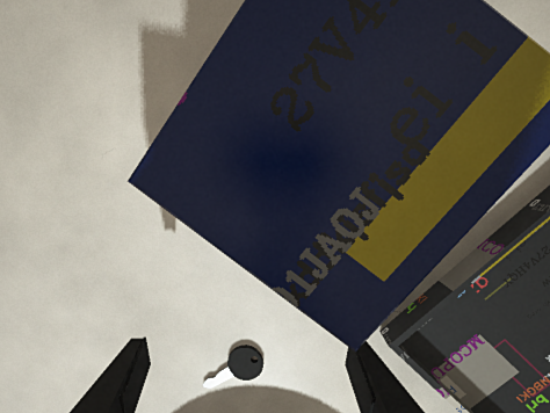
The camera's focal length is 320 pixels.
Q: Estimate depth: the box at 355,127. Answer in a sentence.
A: I'd say 6.5 centimeters.
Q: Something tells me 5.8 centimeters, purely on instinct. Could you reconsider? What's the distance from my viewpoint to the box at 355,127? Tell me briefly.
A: 6.5 centimeters or so.
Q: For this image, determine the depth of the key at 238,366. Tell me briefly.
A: About 16.6 centimeters from the camera.
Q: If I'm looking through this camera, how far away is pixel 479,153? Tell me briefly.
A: Roughly 6.5 centimeters.
